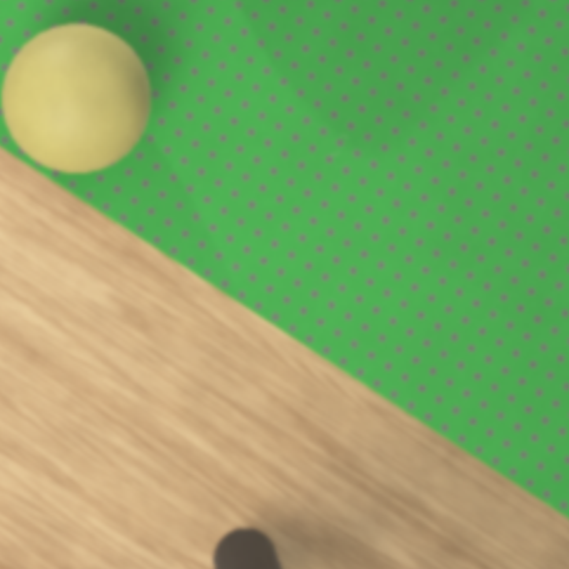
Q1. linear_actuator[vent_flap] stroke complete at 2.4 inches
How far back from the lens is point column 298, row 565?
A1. 52.3 inches

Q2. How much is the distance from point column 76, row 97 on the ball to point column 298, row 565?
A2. 41.2 inches

